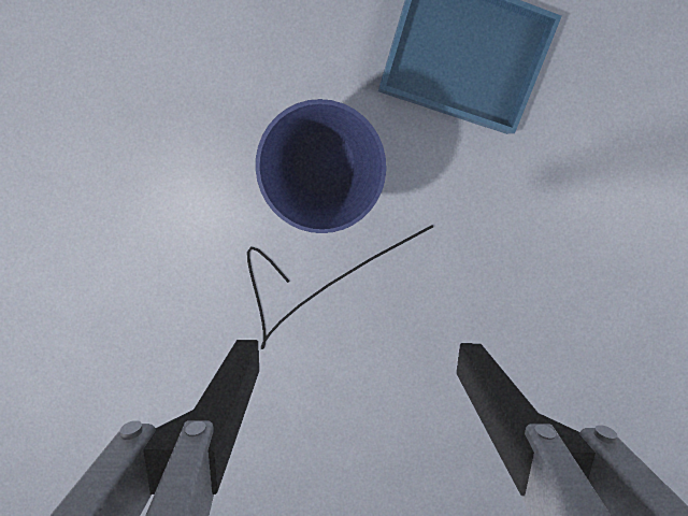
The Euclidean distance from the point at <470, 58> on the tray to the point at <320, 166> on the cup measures 0.165 metres.
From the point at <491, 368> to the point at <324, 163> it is 0.275 metres.
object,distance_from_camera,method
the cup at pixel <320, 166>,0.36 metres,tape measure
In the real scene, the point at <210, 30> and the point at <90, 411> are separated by 0.427 metres, point to point.
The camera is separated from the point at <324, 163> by 0.36 metres.
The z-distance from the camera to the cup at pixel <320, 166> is 0.36 metres.
